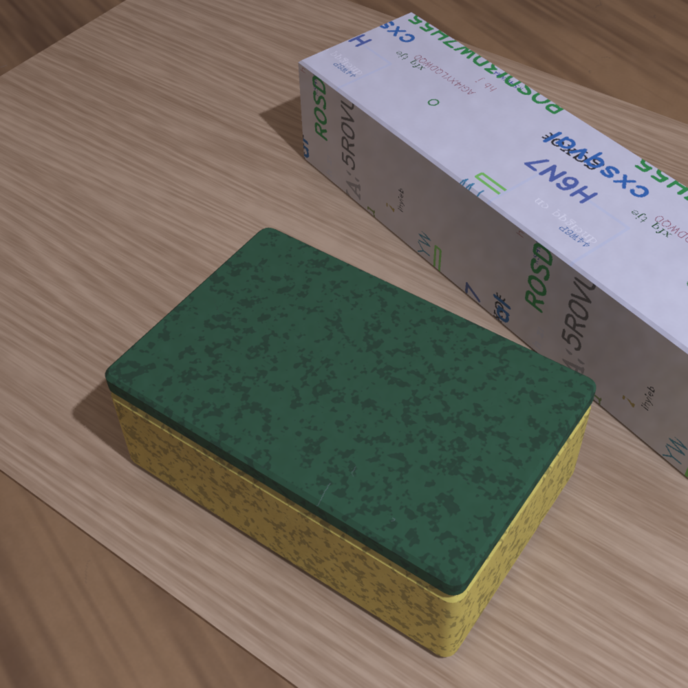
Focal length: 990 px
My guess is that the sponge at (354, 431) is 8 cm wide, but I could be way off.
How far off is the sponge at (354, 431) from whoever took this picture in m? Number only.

0.212

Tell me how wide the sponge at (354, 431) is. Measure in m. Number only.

0.069

